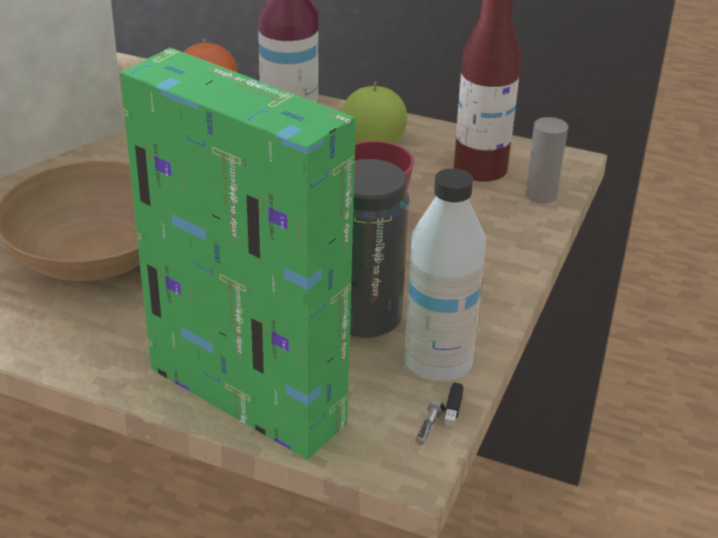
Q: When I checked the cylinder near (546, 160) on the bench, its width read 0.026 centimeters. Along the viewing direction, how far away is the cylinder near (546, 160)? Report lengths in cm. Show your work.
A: 0.026 centimeters can't be right, so I'll go by the picture.
Physical size: about 3.3 cm
Edge pixels: (530, 158), (562, 162)
Size in the image = sqrt((562 - 530)^2 + (162 - 158)^2) = 32 px
Focal length: about 1150 px
Distance from the camera = focal length * physical size / size in the image = 1150 * 3.3 / 32 = 118.6 cm
